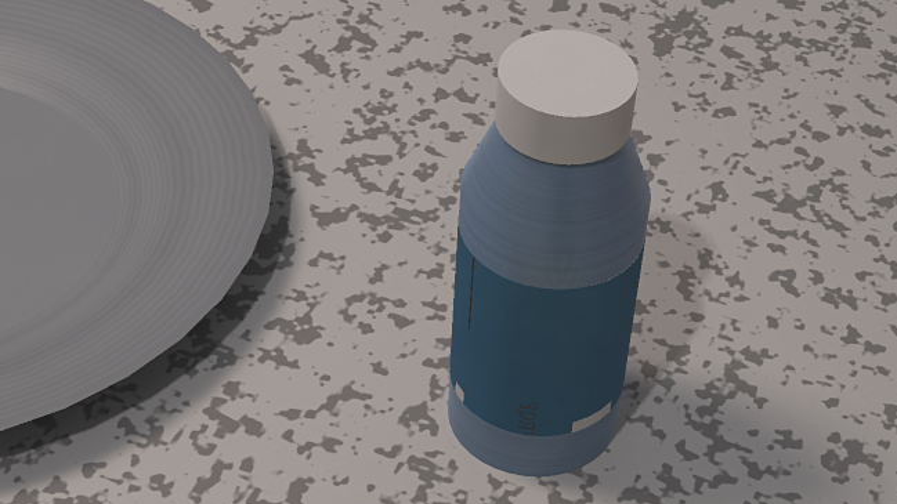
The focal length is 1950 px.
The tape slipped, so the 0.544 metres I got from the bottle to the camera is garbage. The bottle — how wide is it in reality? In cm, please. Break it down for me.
Distance ≈ 44.1 cm
Opposite edges: (456, 246), (642, 259)
Size in the image = √((642 - 456)² + (259 - 246)²) = 186 px
Physical size = distance · size in the image / focal length = 44.1 · 186 / 1950 = 4.2 cm
